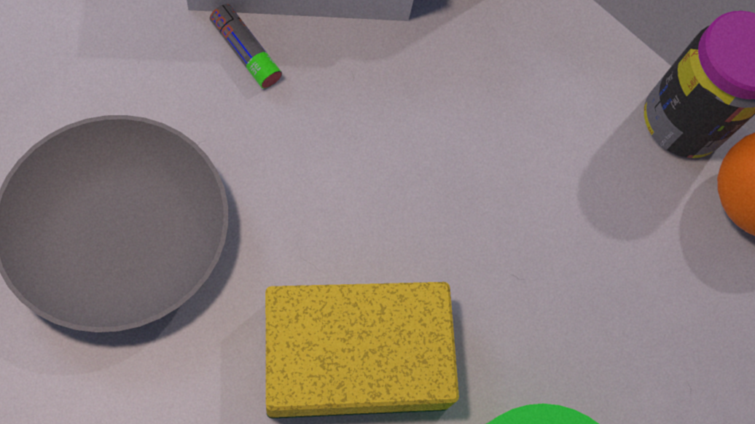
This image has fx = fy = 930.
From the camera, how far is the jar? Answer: 59.1 cm
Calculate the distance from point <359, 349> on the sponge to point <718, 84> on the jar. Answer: 28 cm
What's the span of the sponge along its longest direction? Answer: 11.3 cm
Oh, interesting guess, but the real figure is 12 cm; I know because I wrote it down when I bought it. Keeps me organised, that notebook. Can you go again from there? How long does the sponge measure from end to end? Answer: 12 cm
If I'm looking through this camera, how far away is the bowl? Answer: 63.8 cm
